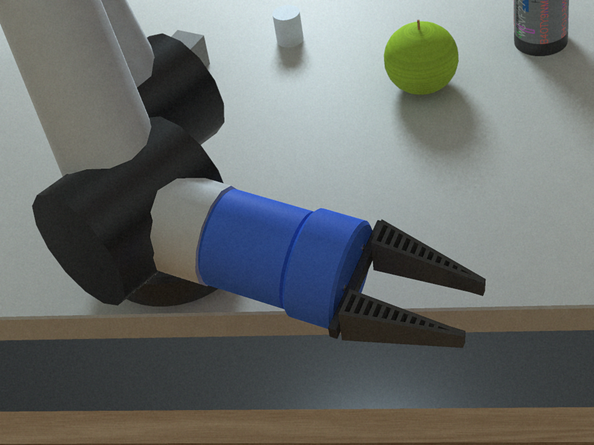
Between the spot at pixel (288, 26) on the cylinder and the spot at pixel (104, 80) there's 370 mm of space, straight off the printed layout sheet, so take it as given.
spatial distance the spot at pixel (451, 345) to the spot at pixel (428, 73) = 343 mm
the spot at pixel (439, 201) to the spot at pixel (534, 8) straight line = 194 mm
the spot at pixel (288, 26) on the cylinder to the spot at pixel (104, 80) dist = 370 mm
